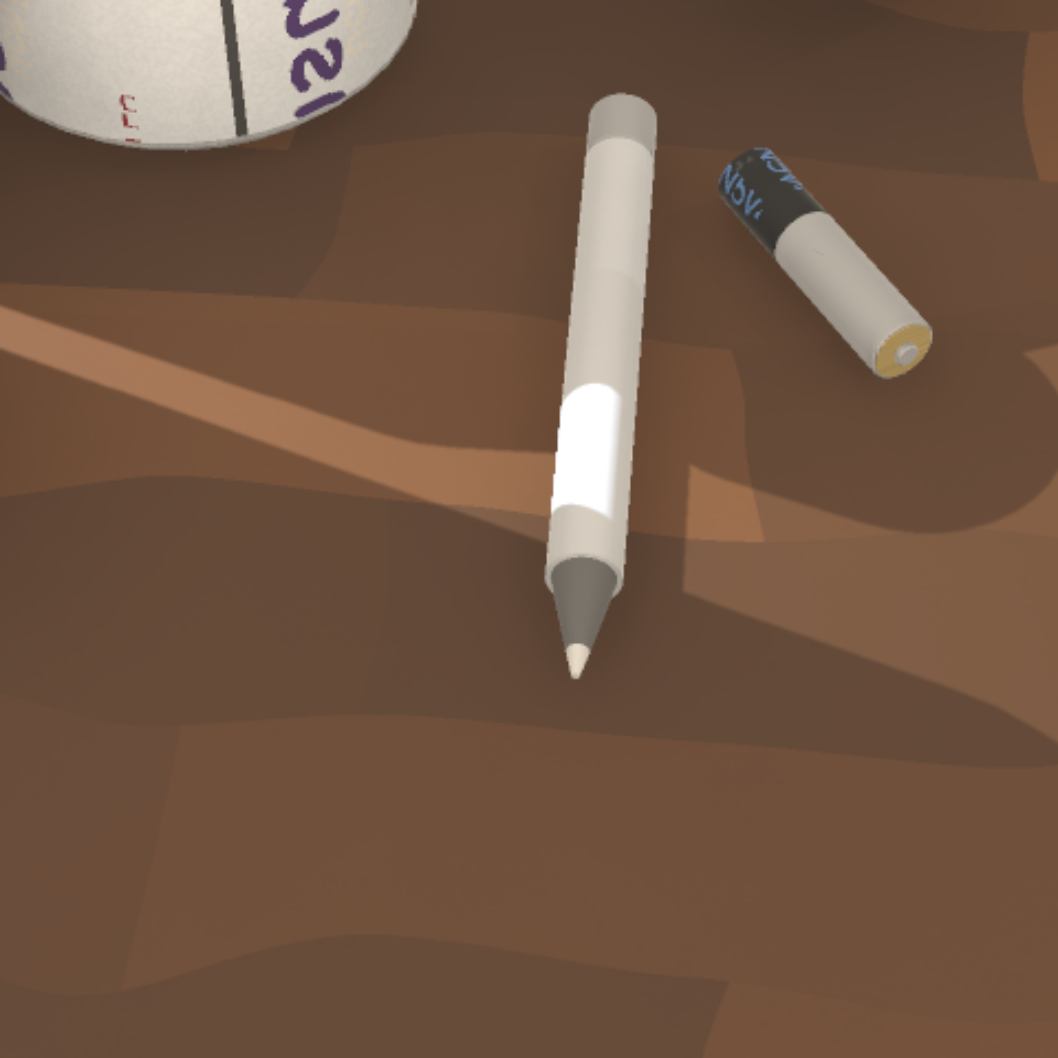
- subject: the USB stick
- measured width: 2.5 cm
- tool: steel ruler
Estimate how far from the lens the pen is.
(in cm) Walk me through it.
Actual size ≈ 1.0 cm
Endpoints: (564, 383), (636, 389)
Size in the image = sqrt((636 - 564)^2 + (389 - 383)^2) = 72 px
Focal length ≈ 3080 px
Distance = focal length * actual size / size in the image = 3080 * 1.0 / 72 = 42.8 cm
